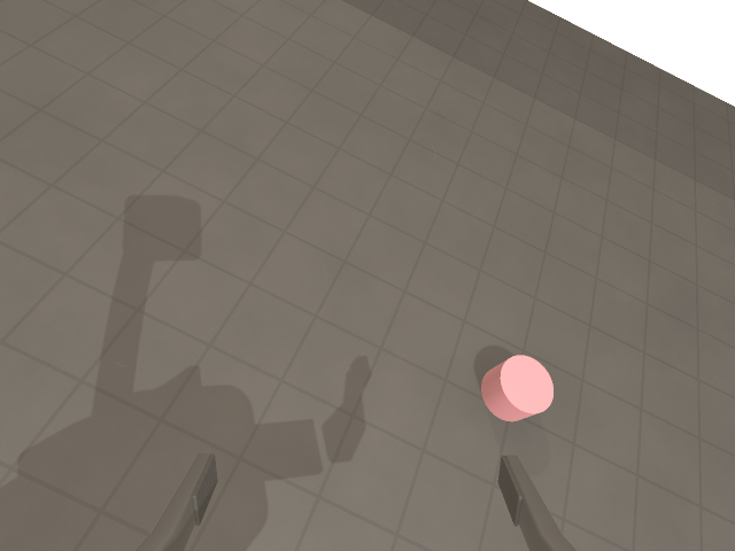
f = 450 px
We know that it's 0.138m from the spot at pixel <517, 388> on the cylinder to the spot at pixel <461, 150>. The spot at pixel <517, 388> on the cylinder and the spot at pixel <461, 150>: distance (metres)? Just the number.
0.138
